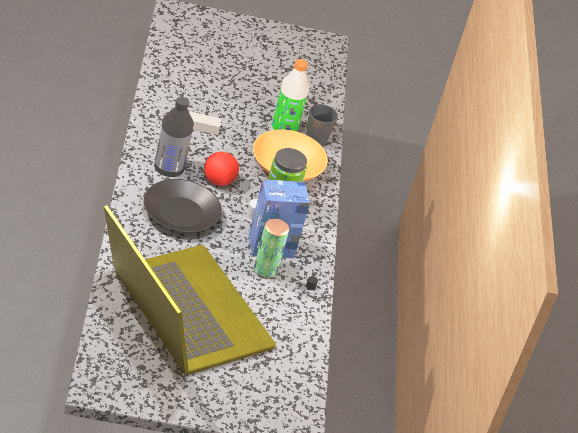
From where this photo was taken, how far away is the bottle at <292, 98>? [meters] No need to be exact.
3.9 meters
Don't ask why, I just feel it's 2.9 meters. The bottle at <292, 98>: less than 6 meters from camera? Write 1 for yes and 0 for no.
1
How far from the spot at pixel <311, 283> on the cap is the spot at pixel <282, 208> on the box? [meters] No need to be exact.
0.2 meters
